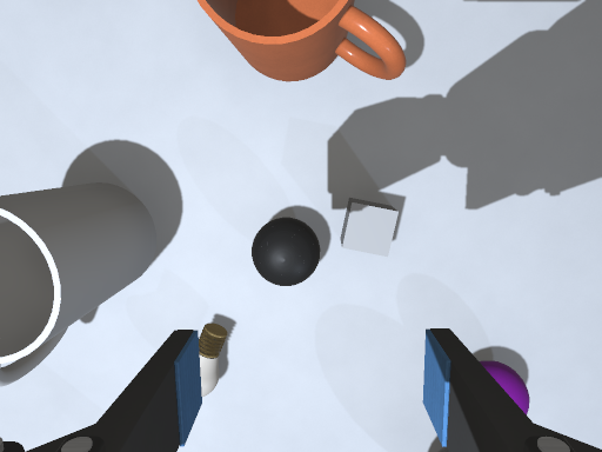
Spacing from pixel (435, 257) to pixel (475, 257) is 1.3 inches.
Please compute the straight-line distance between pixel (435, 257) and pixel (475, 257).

1.3 inches

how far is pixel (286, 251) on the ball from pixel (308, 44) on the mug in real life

5.6 inches

